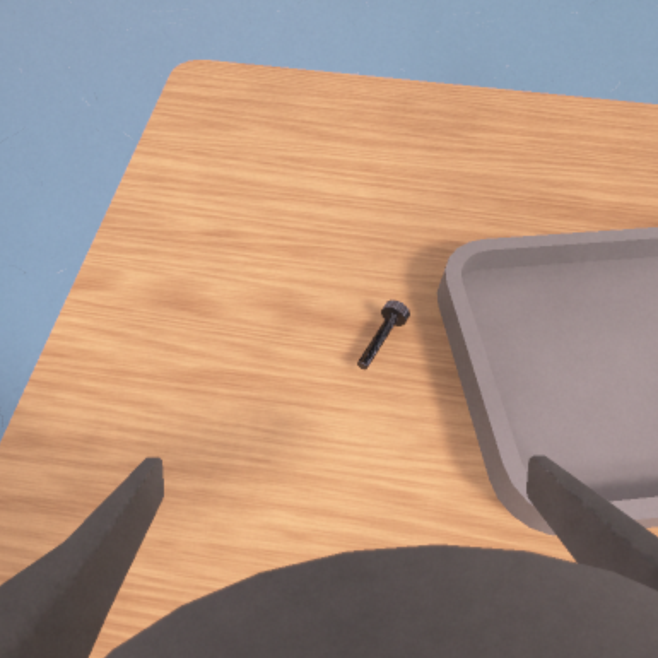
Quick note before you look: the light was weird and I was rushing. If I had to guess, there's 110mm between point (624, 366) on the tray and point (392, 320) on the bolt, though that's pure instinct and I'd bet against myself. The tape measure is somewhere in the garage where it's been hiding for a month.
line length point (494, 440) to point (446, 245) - 109mm.
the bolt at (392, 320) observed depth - 239mm.
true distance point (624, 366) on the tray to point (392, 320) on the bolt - 99mm.
